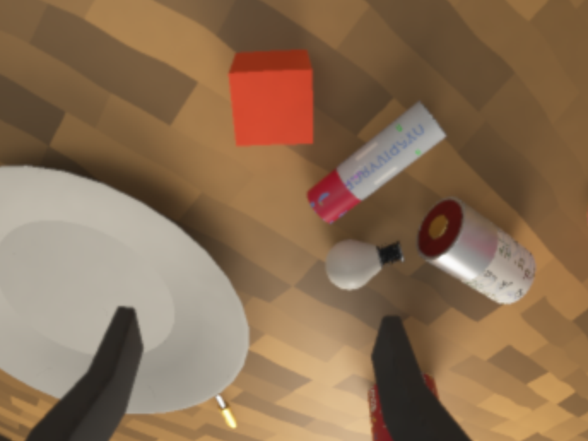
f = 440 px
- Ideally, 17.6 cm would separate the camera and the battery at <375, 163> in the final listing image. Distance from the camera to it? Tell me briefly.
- I'd say 17.7 cm.
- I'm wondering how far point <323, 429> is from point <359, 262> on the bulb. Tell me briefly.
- It comes to 21.8 cm.
